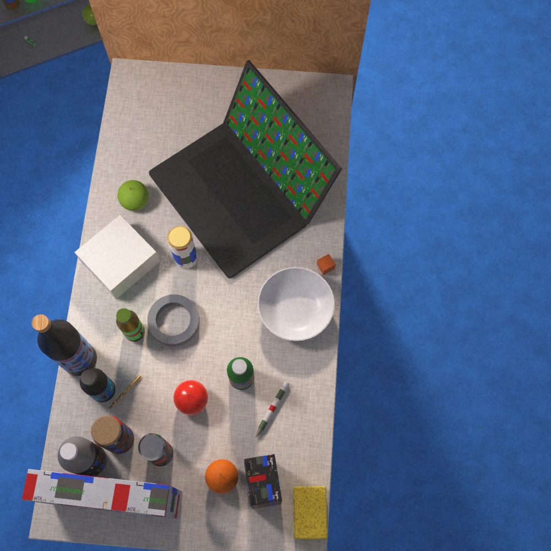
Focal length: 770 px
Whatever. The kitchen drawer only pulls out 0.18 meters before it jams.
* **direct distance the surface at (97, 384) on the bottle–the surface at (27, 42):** 1.88 meters
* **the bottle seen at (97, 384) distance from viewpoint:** 1.54 meters
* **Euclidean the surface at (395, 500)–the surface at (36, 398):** 1.2 meters
